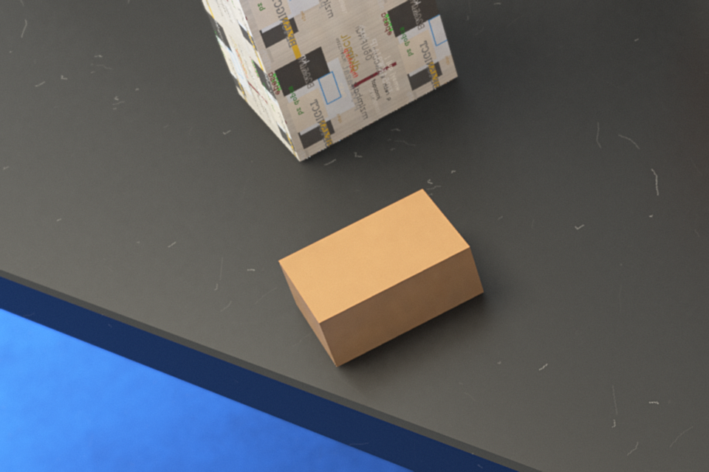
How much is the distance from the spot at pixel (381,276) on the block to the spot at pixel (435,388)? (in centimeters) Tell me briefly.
Approximately 4.7 centimeters.
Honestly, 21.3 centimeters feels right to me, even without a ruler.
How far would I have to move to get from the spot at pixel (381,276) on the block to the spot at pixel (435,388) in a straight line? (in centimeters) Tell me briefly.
About 4.7 centimeters.
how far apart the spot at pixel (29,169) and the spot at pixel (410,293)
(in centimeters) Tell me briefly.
roughly 23.6 centimeters
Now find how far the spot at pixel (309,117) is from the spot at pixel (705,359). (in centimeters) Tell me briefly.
Approximately 21.5 centimeters.
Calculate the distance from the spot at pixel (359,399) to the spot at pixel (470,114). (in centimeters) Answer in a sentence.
They're about 16.1 centimeters apart.
